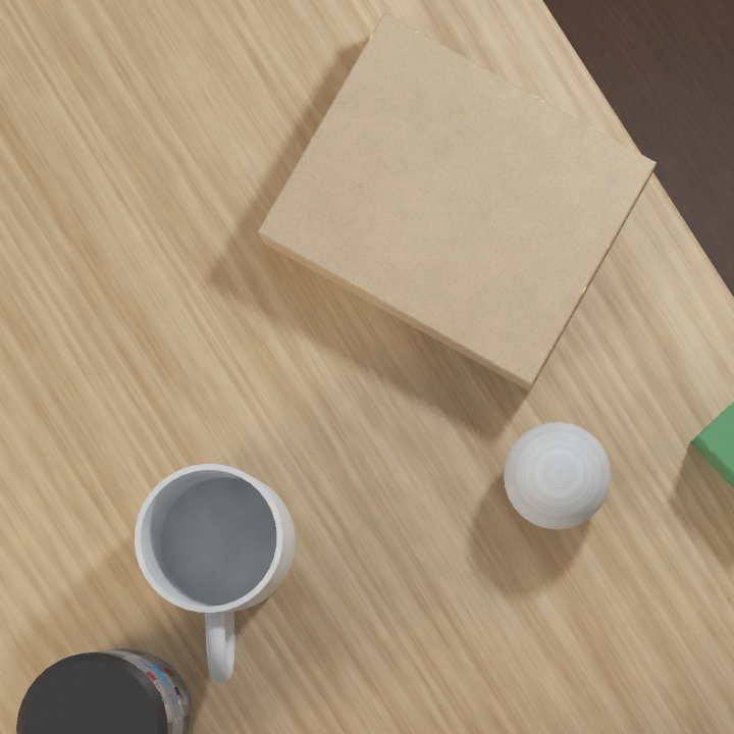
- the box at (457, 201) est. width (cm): 16.7
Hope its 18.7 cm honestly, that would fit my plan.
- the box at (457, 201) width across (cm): 16.7
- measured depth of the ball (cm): 119.1
